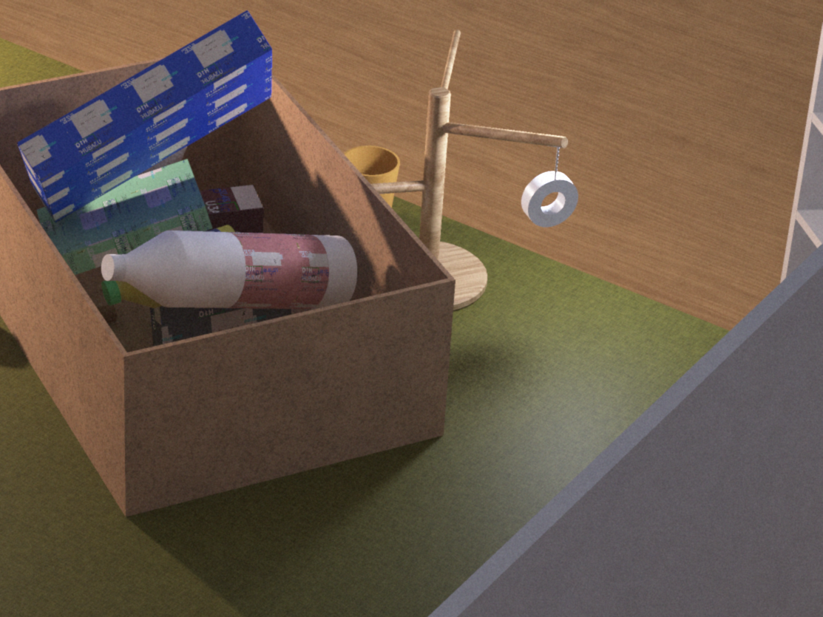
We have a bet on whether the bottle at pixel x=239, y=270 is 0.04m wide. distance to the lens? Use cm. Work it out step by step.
Actual span ≈ 8.7 cm
Opposite edges: (228, 308), (229, 232)
Span in the image = √((229 − 228)² + (308 − 232)²) = 76 px
Focal length ≈ 2570 px
Depth = focal length × actual span ÷ span in the image = 2570 × 8.7 ÷ 76 = 294.2 cm
